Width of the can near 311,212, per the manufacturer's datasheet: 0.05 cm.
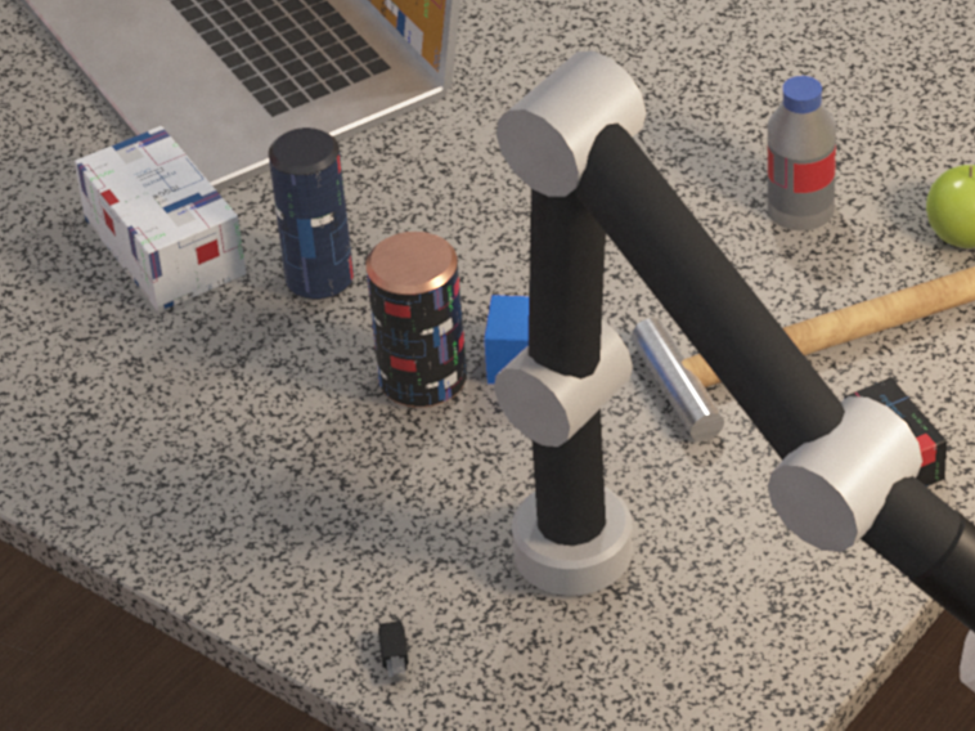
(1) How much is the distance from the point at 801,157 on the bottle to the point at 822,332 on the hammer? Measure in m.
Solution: about 0.15 metres
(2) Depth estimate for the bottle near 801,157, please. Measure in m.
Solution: about 2.39 metres
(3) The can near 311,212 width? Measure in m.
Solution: That 0.05 cm doesn't fit this picture. I'd estimate 0.05 metres.
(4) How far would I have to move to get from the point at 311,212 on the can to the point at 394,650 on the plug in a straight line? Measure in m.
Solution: about 0.38 metres
